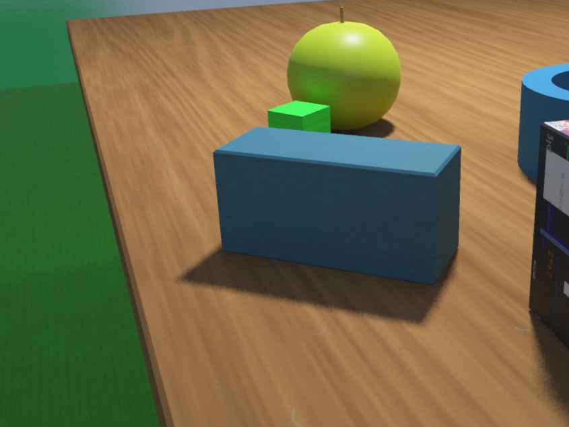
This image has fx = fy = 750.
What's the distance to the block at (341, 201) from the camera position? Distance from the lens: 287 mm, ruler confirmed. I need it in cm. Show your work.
Distance from the camera = 28.7 cm (given)
There's nothing to calculate: the depth is 28.7 cm.
